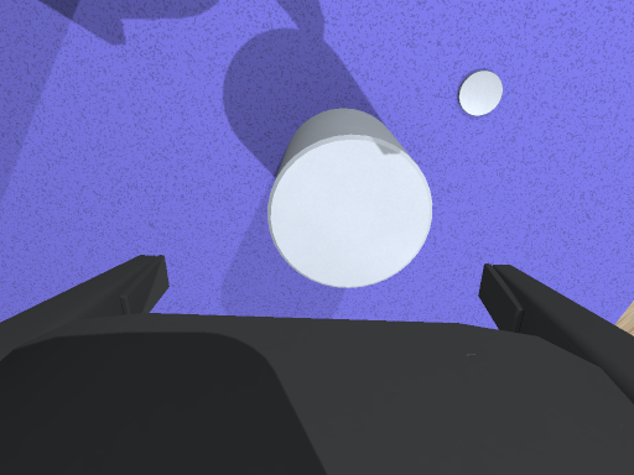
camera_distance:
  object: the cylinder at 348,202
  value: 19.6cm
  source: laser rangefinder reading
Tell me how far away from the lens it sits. 19.6cm
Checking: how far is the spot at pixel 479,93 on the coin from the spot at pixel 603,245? ~16.1cm
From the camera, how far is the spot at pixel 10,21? ~25.2cm
